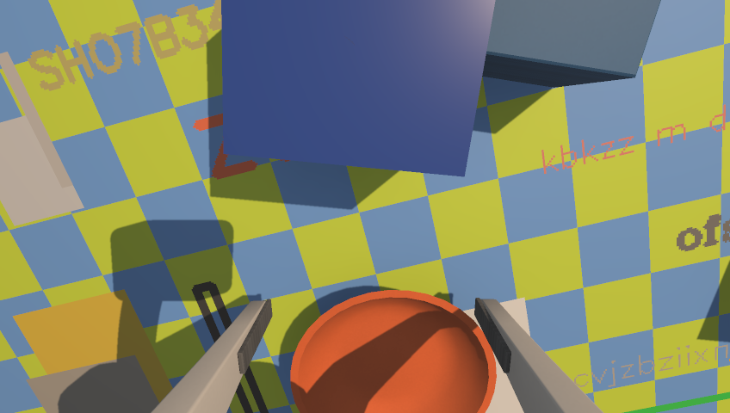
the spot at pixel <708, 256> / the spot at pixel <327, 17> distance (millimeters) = 173
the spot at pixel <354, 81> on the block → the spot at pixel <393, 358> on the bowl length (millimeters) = 120
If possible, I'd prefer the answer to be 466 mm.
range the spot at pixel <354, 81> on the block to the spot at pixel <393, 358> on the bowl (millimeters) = 120
